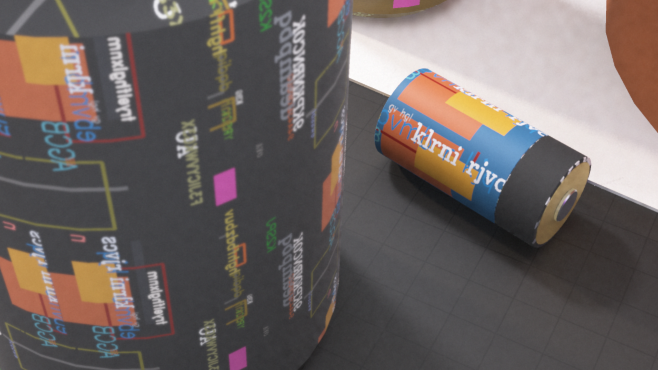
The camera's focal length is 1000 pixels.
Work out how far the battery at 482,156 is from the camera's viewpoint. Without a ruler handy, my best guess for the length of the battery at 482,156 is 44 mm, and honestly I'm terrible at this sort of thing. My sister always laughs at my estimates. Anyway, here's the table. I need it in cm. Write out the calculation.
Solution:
Real span: about 5.4 cm
Edge pixels: (387, 101), (573, 209)
Span in pixels = sqrt((573 - 387)^2 + (209 - 101)^2) = 215 px
Distance = focal length * real span / span in pixels = 1000 * 5.4 / 215 = 25.1 cm
